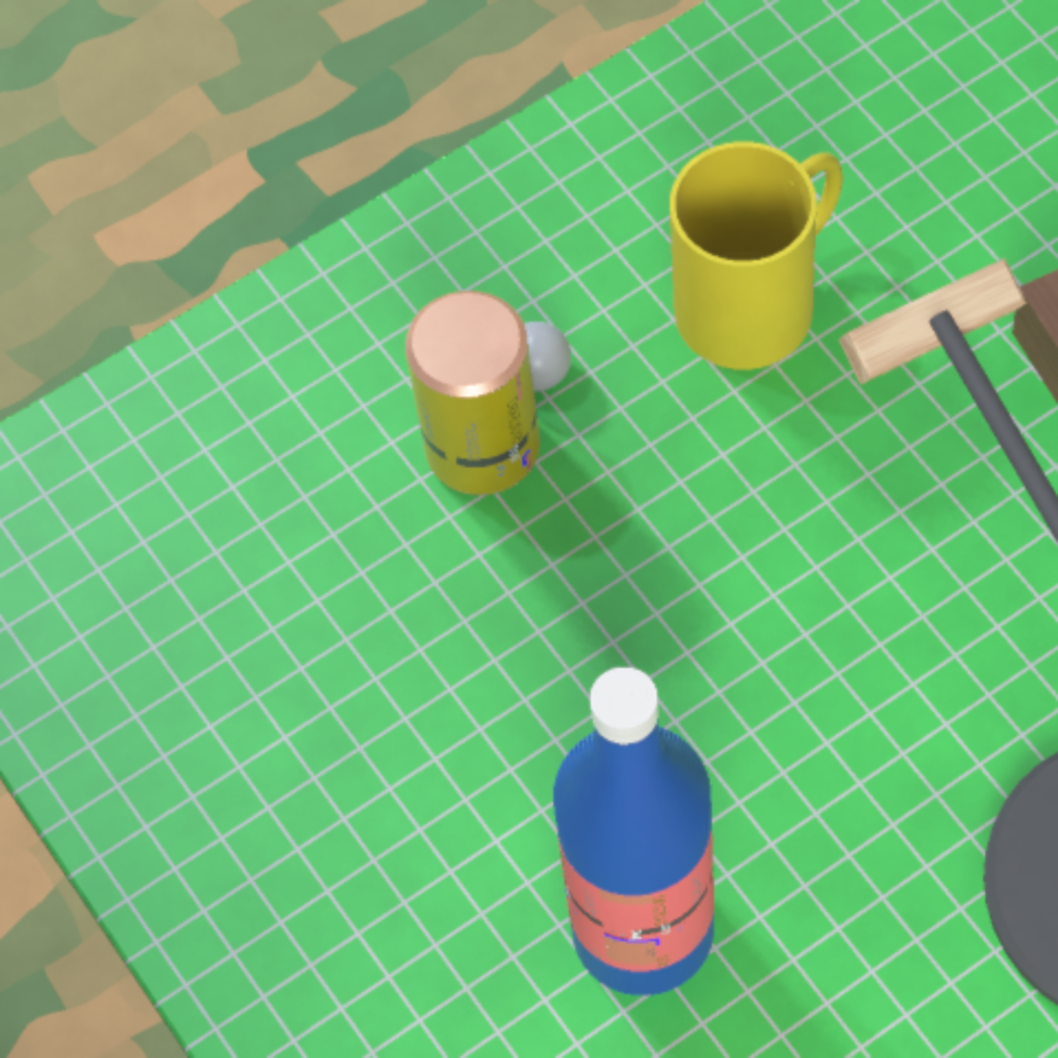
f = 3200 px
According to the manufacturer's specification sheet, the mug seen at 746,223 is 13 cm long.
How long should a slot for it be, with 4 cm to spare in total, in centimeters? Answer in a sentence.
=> Going by the figure you gave, it's 17 cm.
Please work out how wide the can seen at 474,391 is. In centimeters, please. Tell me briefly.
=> 6 cm
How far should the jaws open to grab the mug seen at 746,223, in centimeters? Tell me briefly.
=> 8 cm
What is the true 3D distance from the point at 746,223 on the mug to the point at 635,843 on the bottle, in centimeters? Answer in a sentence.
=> I get 48 cm.
